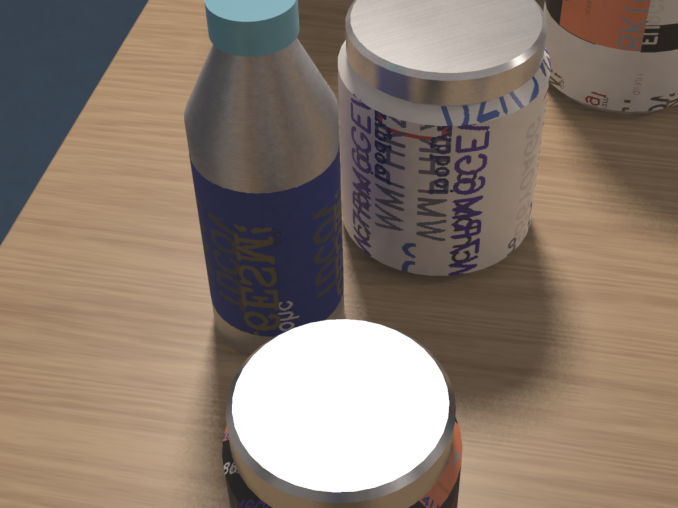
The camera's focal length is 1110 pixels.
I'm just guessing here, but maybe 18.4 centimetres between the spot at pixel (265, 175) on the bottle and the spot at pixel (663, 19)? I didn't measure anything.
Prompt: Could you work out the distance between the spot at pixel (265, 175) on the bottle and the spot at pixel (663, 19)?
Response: roughly 23.2 centimetres

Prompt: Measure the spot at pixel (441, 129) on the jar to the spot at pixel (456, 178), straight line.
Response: roughly 2.5 centimetres

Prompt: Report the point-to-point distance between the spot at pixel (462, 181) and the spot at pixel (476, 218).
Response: roughly 2.2 centimetres

